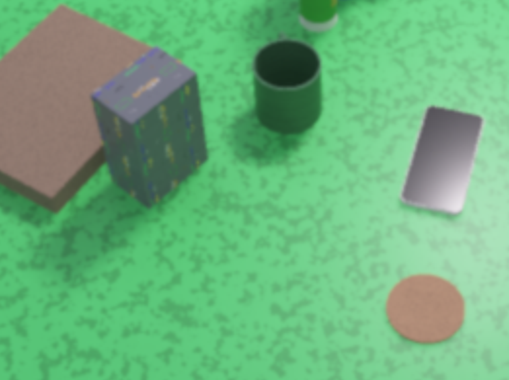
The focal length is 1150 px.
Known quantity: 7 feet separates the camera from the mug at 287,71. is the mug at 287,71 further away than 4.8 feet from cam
yes
